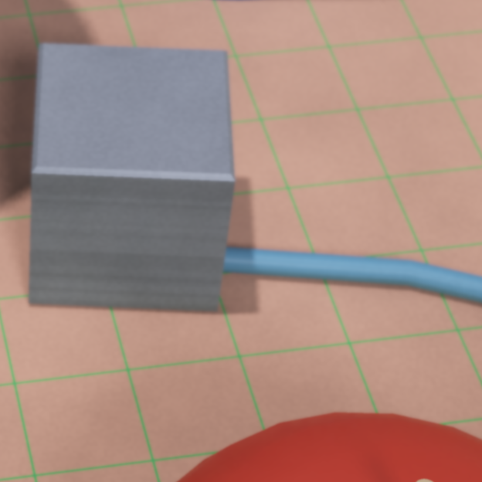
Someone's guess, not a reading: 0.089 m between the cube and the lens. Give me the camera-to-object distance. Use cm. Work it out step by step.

Real size ≈ 3.3 cm
Edges: (31, 173), (235, 181)
Size in the image = √((235 - 31)² + (181 - 173)²) = 204 px
Focal length ≈ 1810 px
Depth = focal length × real size / size in the image = 1810 × 3.3 / 204 = 29.3 cm
